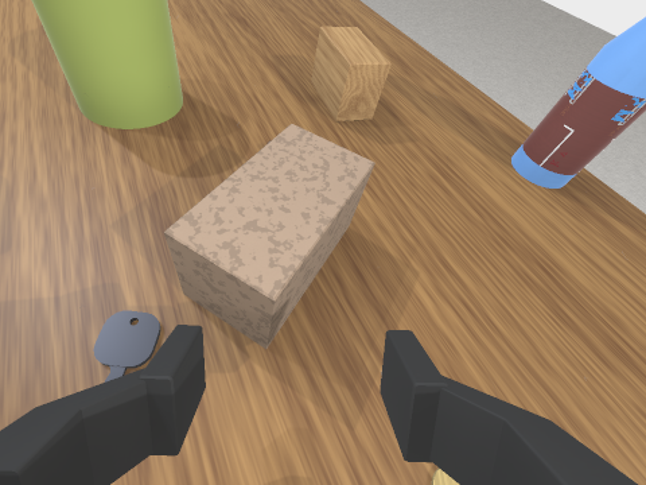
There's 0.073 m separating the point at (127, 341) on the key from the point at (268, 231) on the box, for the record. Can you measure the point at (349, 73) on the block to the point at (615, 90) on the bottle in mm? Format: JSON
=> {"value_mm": 148}
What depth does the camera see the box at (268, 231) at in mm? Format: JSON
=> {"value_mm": 111}
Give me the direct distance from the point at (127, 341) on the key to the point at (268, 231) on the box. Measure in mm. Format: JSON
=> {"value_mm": 73}
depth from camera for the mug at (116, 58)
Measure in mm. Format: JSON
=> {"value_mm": 164}
